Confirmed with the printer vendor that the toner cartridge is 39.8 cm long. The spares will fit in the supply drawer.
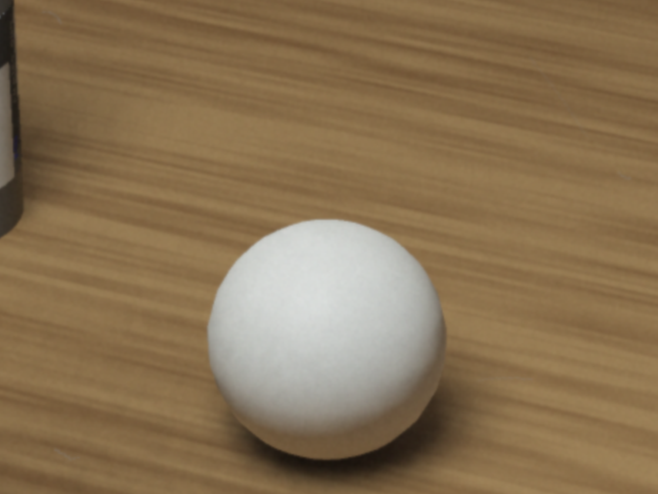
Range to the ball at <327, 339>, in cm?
77.2cm

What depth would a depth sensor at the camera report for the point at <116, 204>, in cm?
91.3cm

